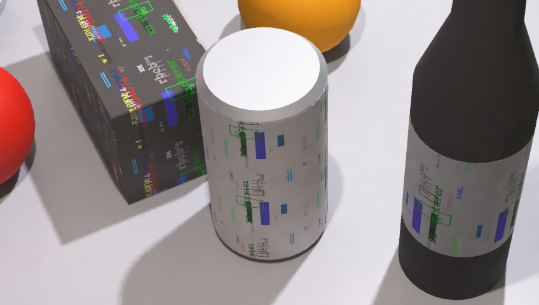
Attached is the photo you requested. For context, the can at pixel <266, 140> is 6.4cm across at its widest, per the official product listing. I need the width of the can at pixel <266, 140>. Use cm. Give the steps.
Actual size ≈ 6.4 cm (from the question)
So the width is 6.4 cm.
